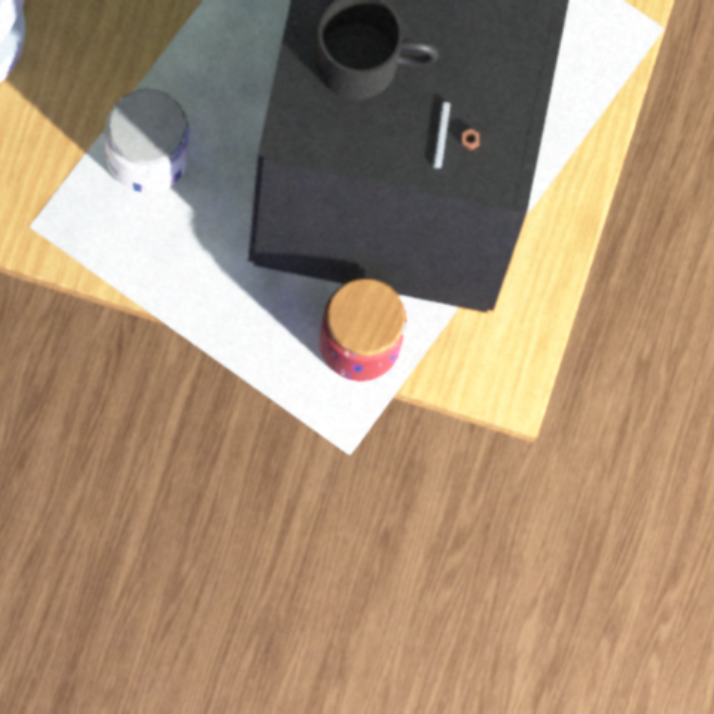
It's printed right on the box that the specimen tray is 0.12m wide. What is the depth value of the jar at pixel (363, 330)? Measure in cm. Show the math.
Actual span ≈ 8.2 cm
Endpoints: (323, 320), (403, 340)
Span in pixels = √((403 − 323)² + (340 − 320)²) = 82 px
Focal length ≈ 4150 px
Depth = focal length × actual span / span in pixels = 4150 × 8.2 / 82 = 415.0 cm
